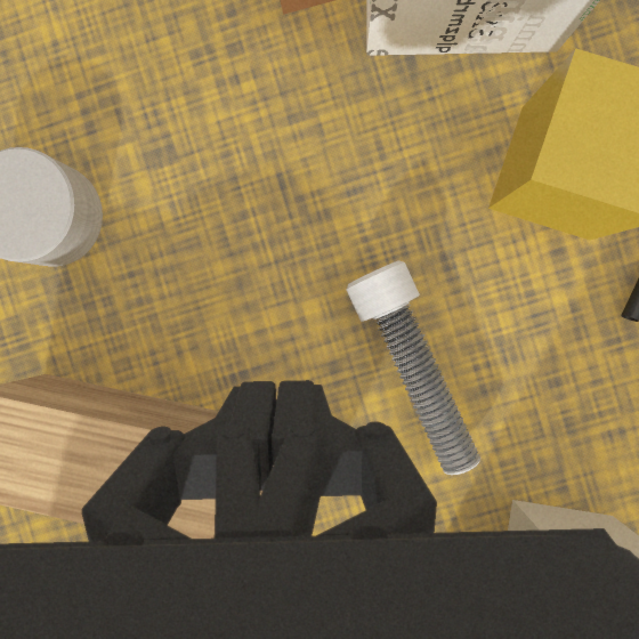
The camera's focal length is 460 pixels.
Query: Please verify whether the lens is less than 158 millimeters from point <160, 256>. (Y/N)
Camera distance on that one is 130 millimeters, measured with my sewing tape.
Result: Y
